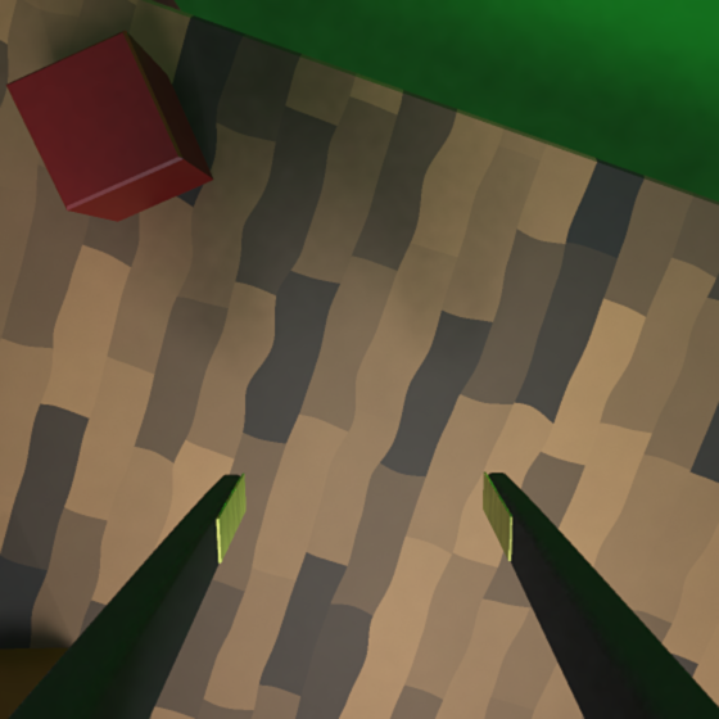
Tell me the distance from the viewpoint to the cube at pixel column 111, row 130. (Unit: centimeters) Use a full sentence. The camera depth at the cube at pixel column 111, row 130 is 19.2 cm.
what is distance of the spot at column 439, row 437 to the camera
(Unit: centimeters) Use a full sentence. The spot at column 439, row 437 has a depth from the camera of 25.7 cm.
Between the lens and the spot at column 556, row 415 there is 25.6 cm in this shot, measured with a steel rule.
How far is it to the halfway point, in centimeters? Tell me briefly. That would be 12.8 cm.
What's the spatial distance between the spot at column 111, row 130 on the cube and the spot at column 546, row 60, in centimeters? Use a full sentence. The distance from the spot at column 111, row 130 on the cube to the spot at column 546, row 60 is 52.8 cm.
